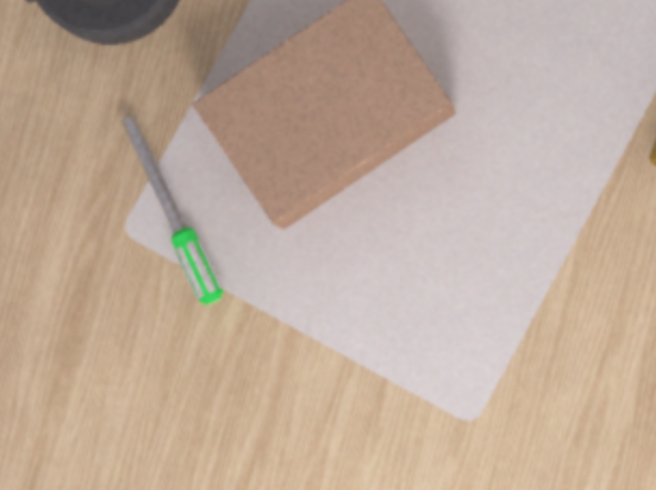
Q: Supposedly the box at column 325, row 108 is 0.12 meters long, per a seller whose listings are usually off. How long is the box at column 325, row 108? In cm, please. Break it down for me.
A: Depth ≈ 111.1 cm
Edges: (235, 168), (413, 48)
Apparent size = √((413 − 235)² + (168 − 48)²) = 215 px
Focal length ≈ 1950 px
Actual size = depth × apparent size ÷ focal length = 111.1 × 215 ÷ 1950 = 12.2 cm
